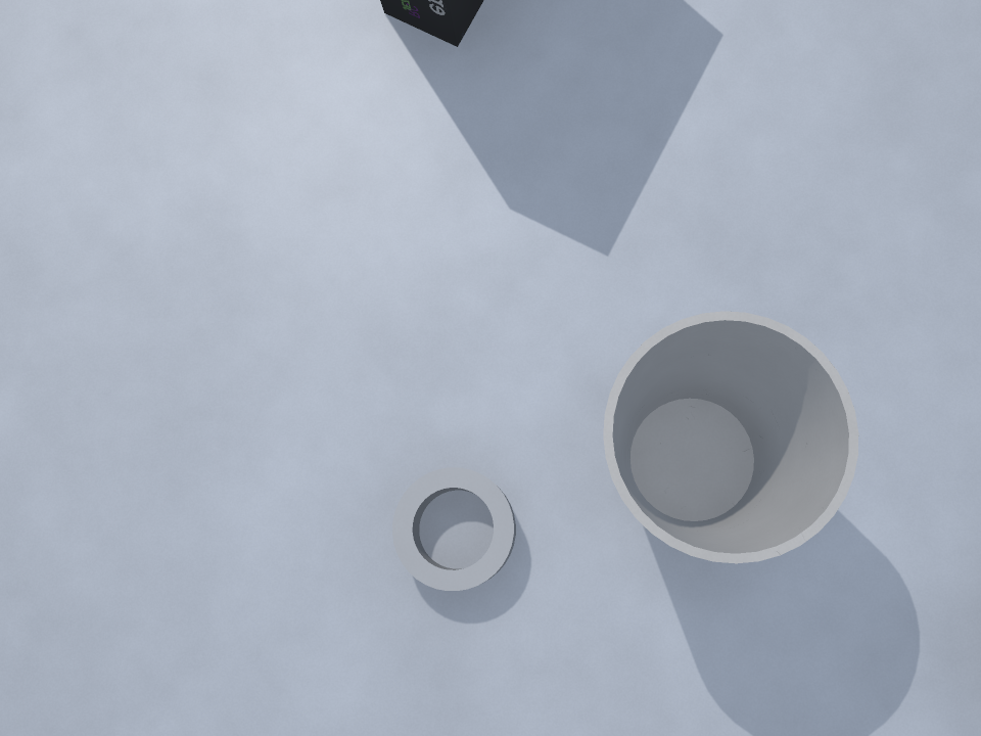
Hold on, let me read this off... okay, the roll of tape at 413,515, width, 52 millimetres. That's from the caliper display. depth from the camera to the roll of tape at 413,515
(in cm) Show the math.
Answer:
Real span = 5.2 cm (your figure)
Edges: (392, 529), (515, 529)
Span in the image = 515 - 392 = 123 px
Focal length: about 980 px
Distance from the camera = focal length * real span / span in the image = 980 * 5.2 / 123 = 41.4 cm
